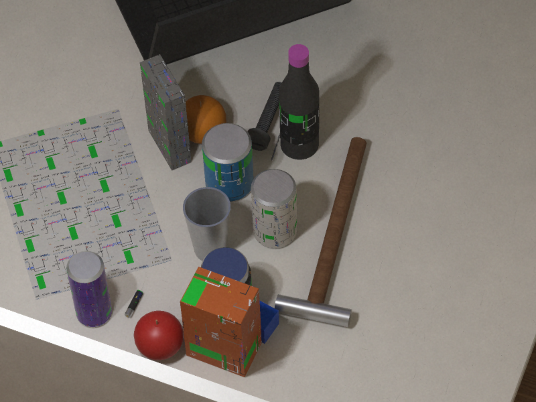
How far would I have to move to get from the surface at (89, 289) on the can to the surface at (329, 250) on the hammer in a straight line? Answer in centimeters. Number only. 37
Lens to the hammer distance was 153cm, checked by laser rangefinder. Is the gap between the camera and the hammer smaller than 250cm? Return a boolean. true
